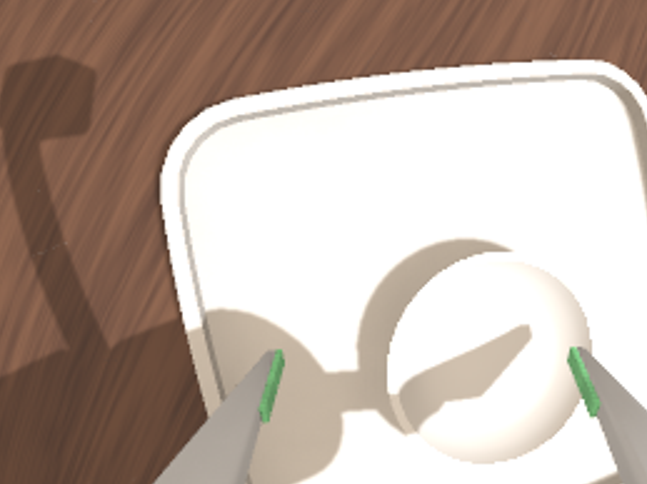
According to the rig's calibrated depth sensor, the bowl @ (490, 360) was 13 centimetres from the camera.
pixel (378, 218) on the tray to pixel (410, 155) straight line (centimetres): 2
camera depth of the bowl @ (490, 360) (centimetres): 13
